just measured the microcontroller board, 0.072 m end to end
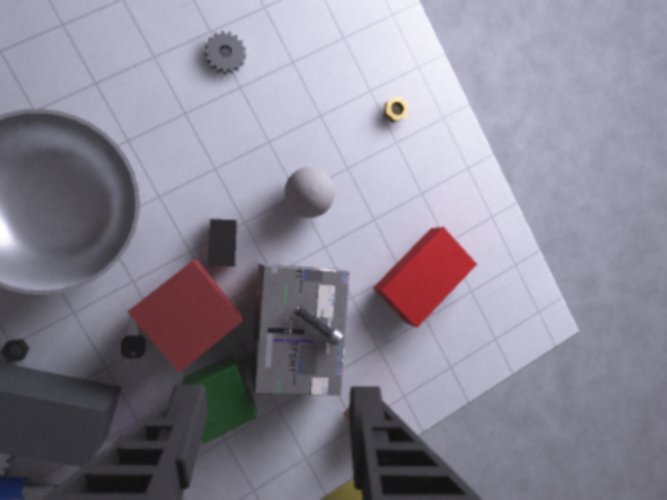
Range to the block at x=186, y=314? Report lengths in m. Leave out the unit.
0.37
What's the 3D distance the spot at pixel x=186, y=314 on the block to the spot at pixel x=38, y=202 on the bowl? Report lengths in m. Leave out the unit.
0.155
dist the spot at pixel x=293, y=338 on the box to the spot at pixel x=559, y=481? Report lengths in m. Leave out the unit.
1.21
